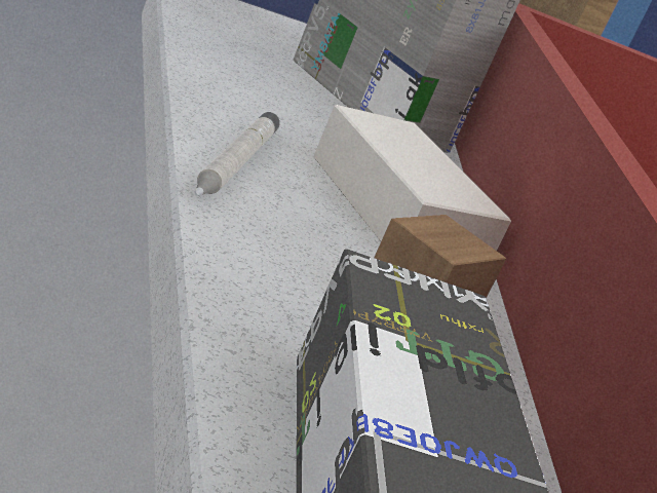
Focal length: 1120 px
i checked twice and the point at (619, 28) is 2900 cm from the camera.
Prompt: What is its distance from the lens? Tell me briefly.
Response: I think there's been a mix-up: it looks like 2935 mm, not 2900 cm.

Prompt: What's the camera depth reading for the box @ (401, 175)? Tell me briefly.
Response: Roughly 429 mm from the viewpoint.

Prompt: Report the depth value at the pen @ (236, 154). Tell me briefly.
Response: Around 431 mm.

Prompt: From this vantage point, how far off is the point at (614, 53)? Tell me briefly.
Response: 588 mm, roughly.

